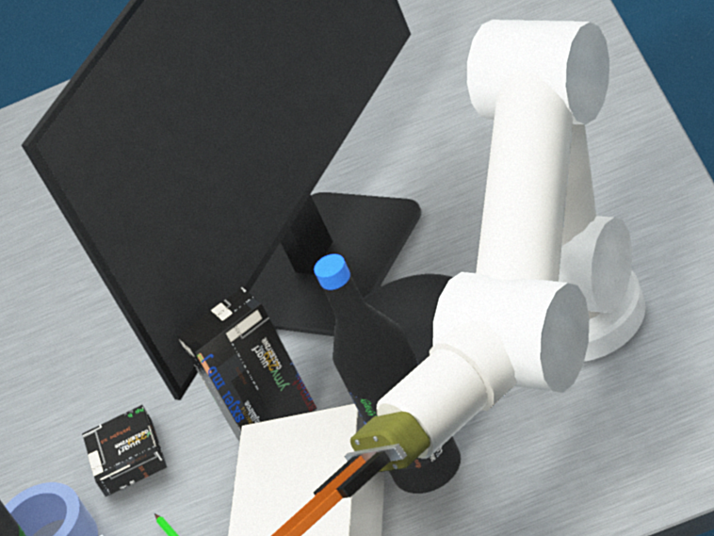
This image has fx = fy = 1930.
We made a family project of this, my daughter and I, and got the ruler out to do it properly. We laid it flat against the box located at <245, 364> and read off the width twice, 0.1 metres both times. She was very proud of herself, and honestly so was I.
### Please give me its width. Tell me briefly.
0.1 metres

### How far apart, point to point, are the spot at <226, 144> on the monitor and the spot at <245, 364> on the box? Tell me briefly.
Straight line: 0.25 metres.

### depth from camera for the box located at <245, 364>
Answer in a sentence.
That's 2.15 metres.

